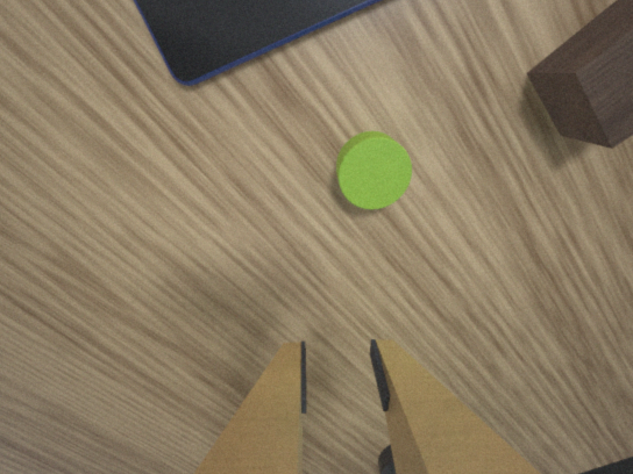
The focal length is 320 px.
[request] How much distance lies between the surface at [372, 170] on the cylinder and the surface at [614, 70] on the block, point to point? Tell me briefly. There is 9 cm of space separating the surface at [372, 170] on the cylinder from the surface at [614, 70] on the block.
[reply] The stated value is 9 cm.
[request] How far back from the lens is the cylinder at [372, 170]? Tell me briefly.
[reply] The camera is 14.8 cm from the cylinder at [372, 170].
